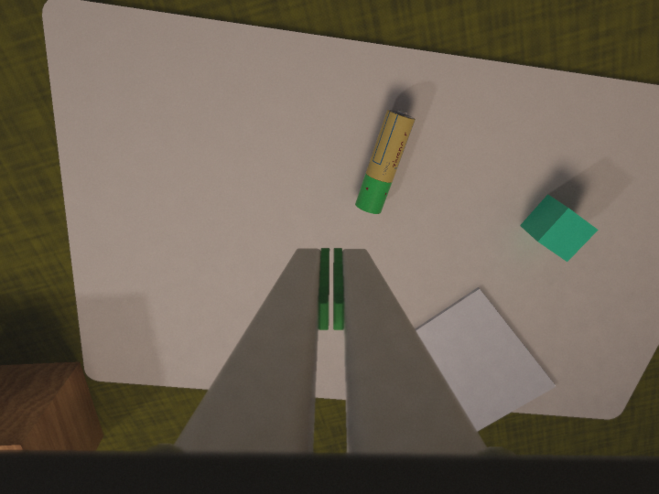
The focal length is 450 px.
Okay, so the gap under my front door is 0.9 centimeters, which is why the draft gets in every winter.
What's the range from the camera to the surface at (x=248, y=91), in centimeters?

It's roughly 21.5 centimeters from the lens.

